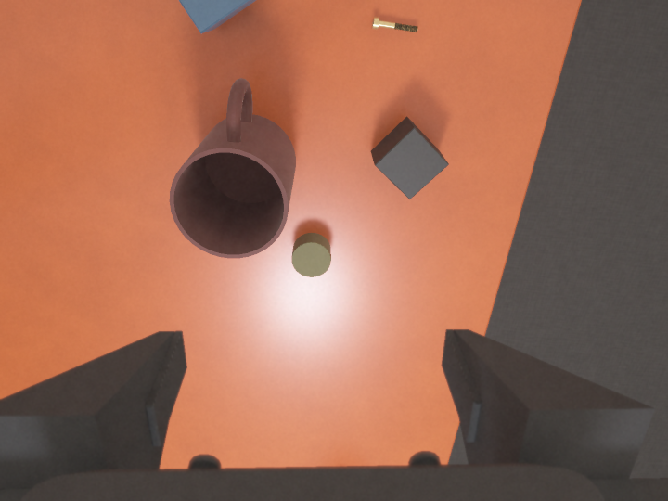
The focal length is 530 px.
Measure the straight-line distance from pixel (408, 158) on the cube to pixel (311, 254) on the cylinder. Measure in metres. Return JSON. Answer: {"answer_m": 0.126}
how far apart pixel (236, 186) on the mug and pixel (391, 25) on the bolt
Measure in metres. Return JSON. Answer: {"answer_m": 0.185}
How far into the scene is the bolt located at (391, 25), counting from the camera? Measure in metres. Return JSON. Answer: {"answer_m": 0.407}
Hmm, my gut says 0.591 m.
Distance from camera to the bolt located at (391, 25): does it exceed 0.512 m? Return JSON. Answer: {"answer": false}
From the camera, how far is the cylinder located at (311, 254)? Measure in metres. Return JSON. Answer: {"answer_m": 0.477}
